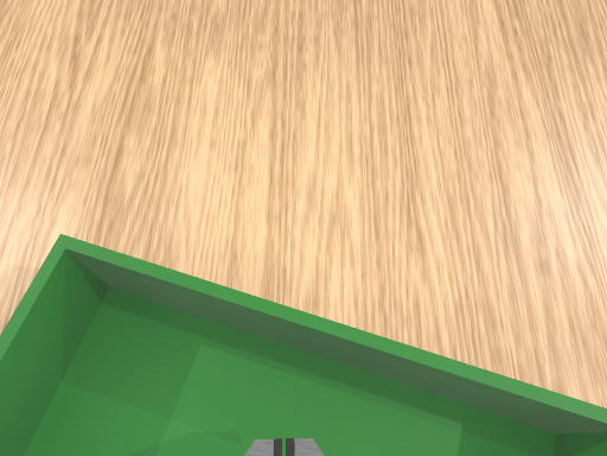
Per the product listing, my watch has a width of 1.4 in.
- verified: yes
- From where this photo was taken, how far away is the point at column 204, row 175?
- around 8.2 in
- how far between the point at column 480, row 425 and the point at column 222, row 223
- around 5 in
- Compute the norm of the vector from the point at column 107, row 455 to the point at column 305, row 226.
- around 4.4 in
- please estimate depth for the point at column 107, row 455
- around 6.2 in
